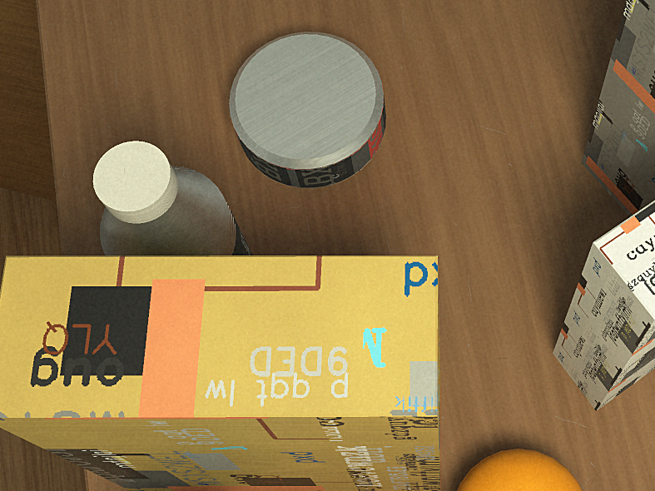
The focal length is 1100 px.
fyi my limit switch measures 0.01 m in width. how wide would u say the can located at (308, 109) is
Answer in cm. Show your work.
Distance from the camera: about 59.9 cm
Edges: (236, 133), (381, 85)
Apparent span = sqrt((381 - 236)^2 + (133 - 85)^2) = 153 px
Actual span = distance from the camera * apparent span / focal length = 59.9 * 153 / 1100 = 8.3 cm
